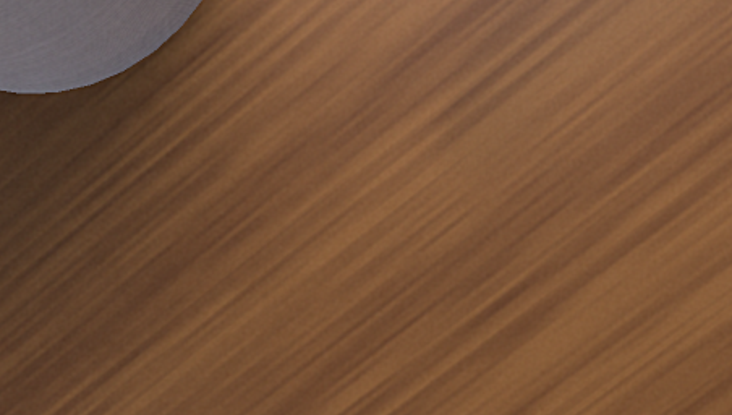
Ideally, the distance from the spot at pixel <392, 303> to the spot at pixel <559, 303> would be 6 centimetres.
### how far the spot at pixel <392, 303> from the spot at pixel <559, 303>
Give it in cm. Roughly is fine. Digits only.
3

